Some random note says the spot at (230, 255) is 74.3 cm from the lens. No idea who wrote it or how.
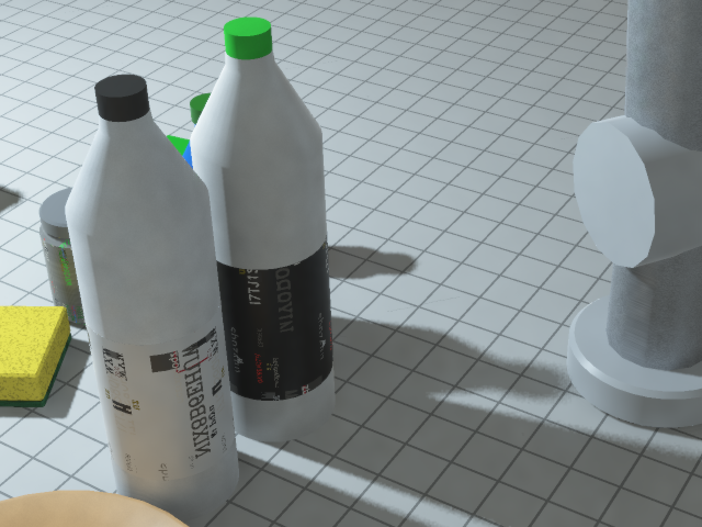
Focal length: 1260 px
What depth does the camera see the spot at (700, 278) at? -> 89.1 cm.
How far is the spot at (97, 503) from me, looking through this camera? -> 85.8 cm.
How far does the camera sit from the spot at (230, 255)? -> 84.6 cm.
